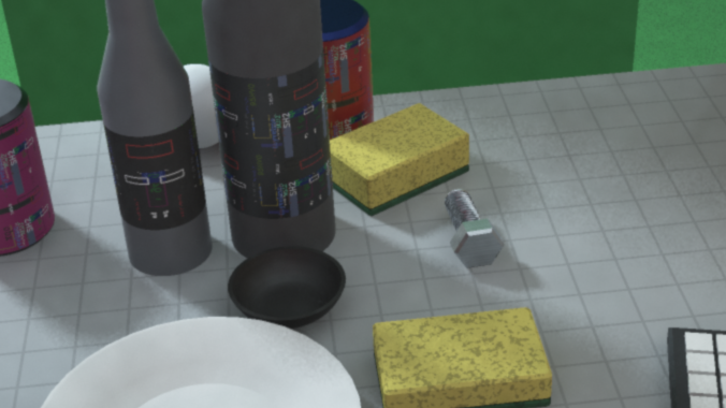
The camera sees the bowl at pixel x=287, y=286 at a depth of 87 centimeters.
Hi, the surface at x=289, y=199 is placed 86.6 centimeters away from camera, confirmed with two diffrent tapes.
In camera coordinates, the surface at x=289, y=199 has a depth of 86.6 centimeters.
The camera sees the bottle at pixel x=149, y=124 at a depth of 82.1 centimeters.
